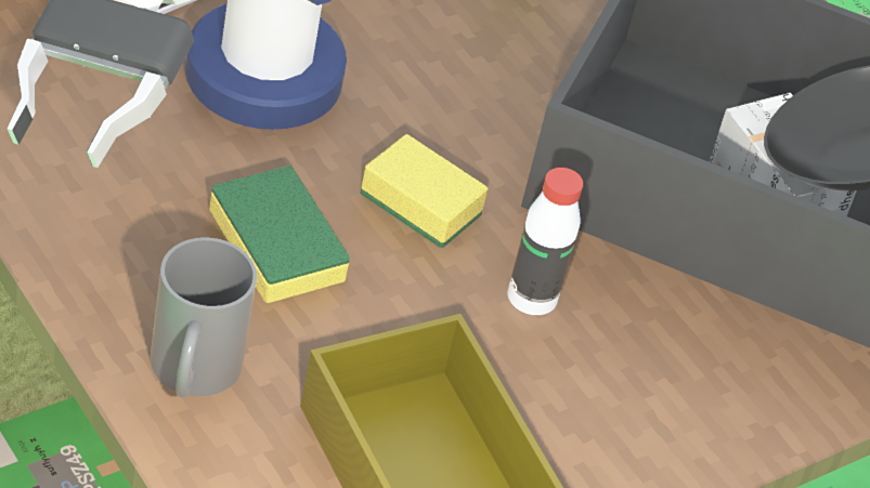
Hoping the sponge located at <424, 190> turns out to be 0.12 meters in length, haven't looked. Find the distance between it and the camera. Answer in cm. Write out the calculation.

Real size: about 9.8 cm
Edges: (376, 158), (472, 223)
Apparent size = sqrt((472 - 376)^2 + (223 - 158)^2) = 116 px
Focal length: about 2510 px
Distance = focal length * real size / apparent size = 2510 * 9.8 / 116 = 212.1 cm
